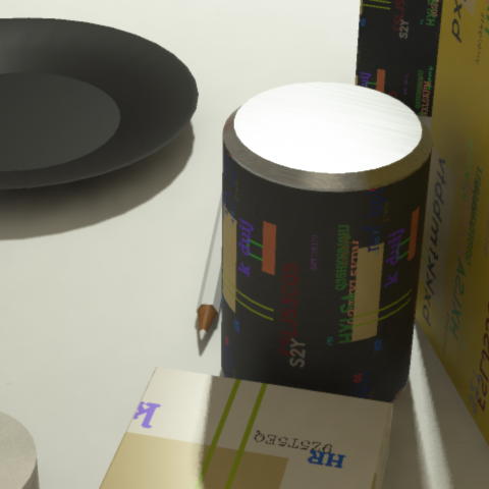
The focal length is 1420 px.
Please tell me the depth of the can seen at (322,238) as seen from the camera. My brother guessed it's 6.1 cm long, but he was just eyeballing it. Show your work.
Real size ~ 11.3 cm
Endpoints: (302, 388), (333, 82)
Size in the image = sqrt((333 - 302)**2 + (388 - 82)**2) = 308 px
Distance from the camera = focal length * real size / size in the image = 1420 * 11.3 / 308 = 52.1 cm
